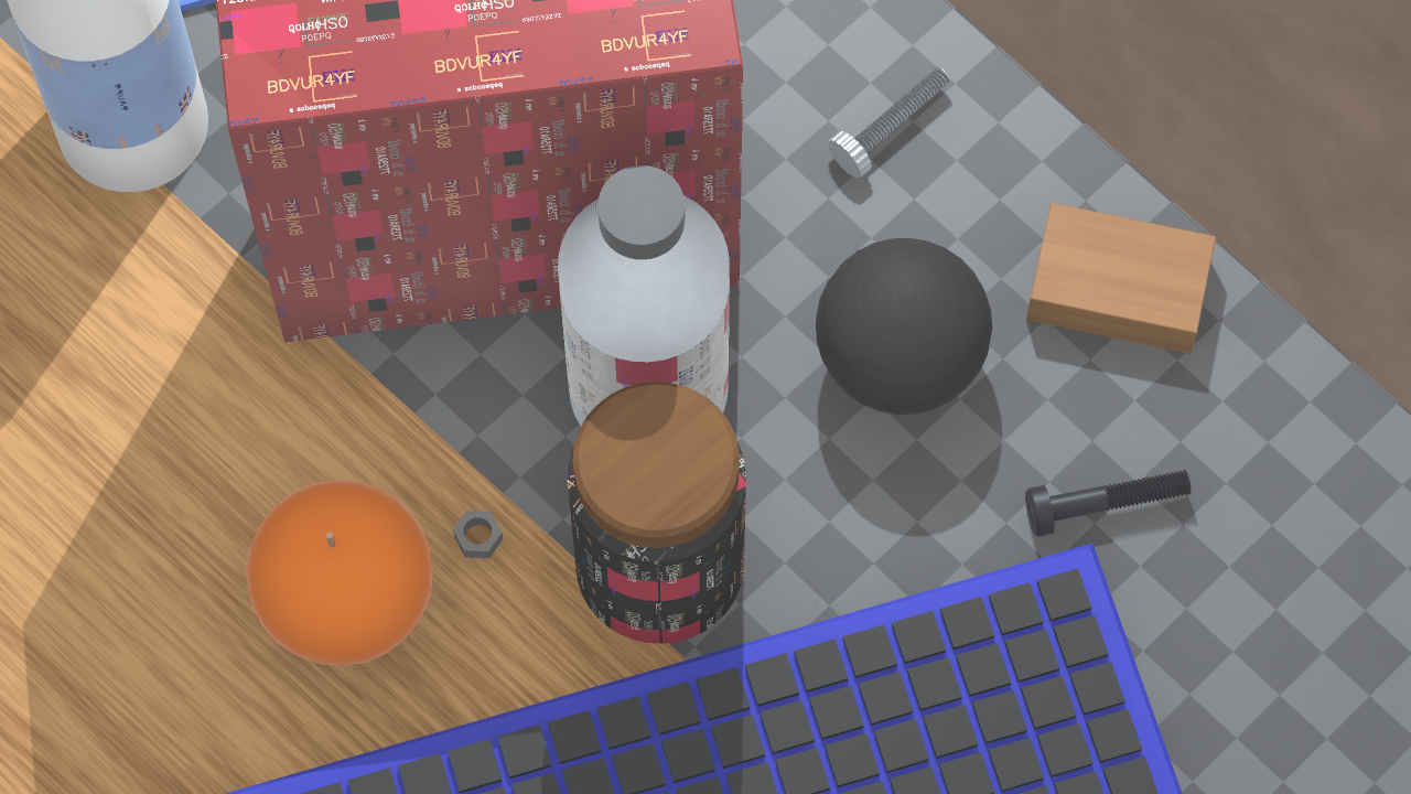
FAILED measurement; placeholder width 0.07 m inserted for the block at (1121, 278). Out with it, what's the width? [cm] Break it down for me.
Depth ≈ 150.7 cm
Endpoints: (1039, 261), (1204, 295)
Span in the image = √((1204 − 1039)² + (295 − 261)²) = 168 px
Focal length ≈ 3930 px
Physical span = depth × span in the image ÷ focal length = 150.7 × 168 ÷ 3930 = 6.4 cm
